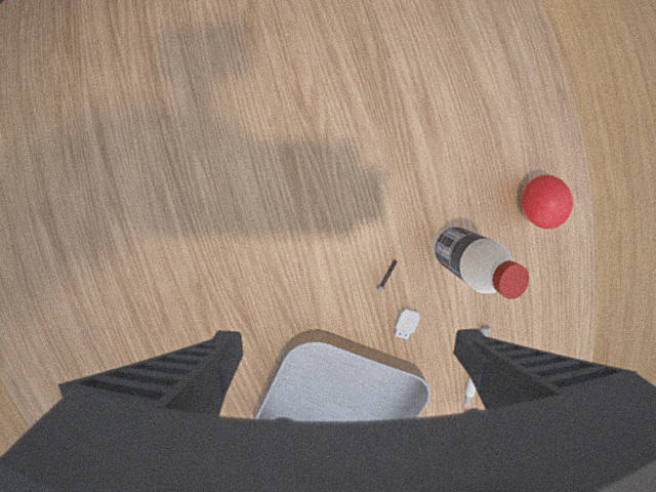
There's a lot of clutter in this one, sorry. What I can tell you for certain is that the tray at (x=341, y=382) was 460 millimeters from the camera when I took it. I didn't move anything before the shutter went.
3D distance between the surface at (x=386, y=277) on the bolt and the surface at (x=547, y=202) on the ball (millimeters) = 227
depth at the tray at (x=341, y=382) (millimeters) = 460
